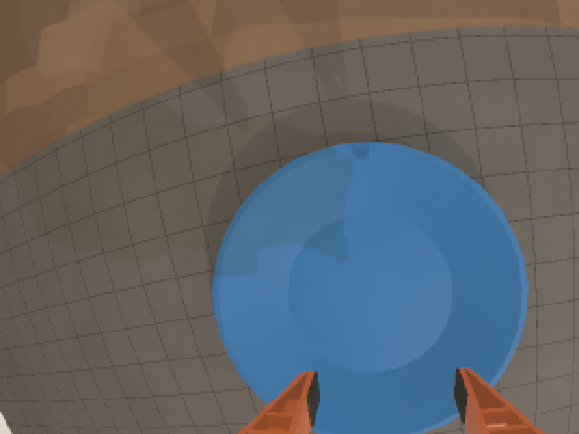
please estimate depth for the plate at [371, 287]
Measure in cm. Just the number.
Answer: 19.5
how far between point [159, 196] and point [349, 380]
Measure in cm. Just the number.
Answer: 14.9
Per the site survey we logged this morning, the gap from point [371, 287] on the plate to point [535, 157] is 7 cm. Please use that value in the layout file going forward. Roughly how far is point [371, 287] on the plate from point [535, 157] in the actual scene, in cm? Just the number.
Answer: 7
